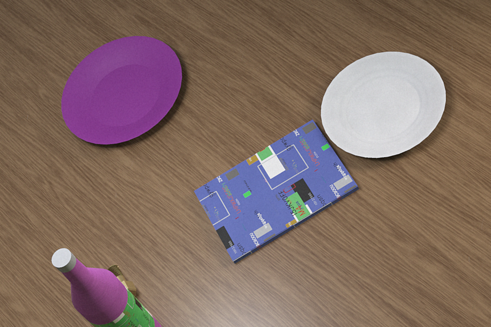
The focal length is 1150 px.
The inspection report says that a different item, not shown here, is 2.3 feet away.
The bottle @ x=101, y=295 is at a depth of 5.5 feet.
